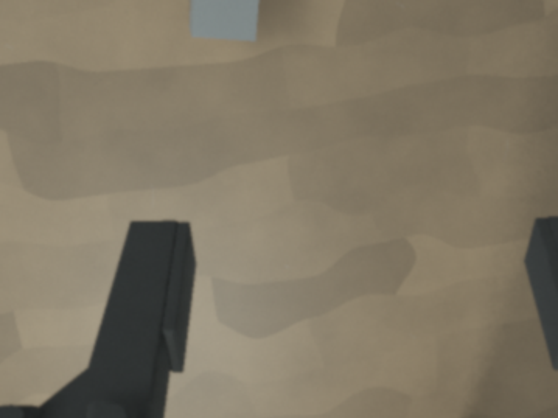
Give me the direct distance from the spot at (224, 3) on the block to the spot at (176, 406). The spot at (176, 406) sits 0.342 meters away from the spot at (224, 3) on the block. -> 0.342 meters
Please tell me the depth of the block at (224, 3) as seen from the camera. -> approx. 0.524 meters
